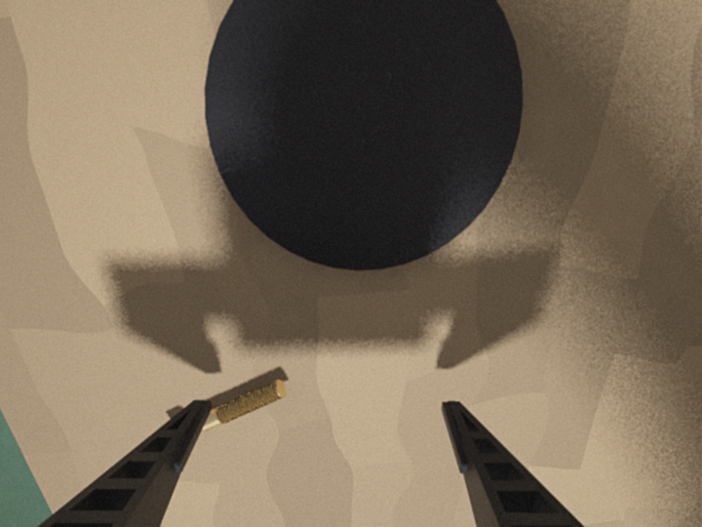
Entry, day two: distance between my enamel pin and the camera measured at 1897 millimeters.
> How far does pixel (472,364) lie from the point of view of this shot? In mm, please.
154 millimeters
